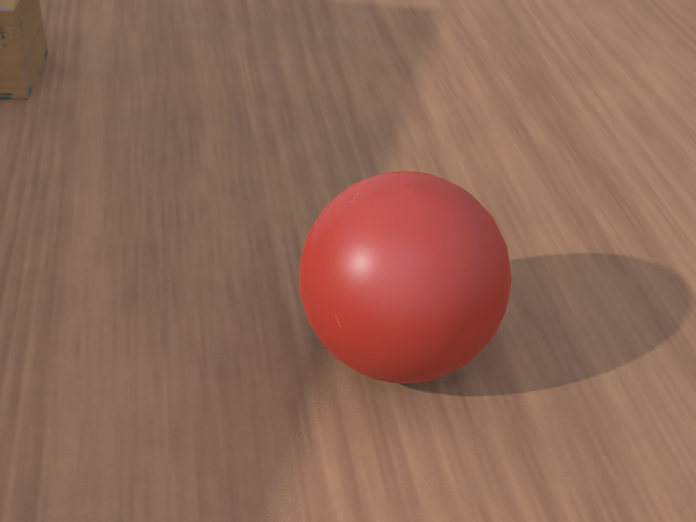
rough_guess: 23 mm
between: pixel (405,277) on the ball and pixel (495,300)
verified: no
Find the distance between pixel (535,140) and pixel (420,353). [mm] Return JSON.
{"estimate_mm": 168}
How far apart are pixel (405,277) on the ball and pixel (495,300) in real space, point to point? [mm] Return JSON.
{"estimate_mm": 27}
